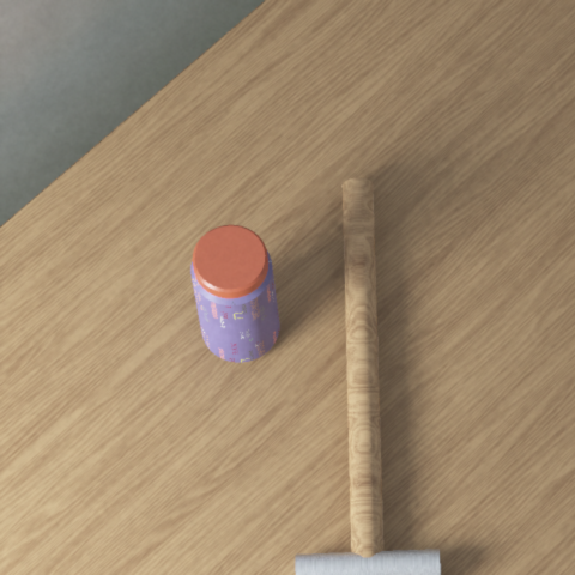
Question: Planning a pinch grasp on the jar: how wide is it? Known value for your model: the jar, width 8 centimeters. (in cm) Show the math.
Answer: Real size: about 8.0 cm (as stated)
There's nothing to calculate: the width is 8.0 cm.
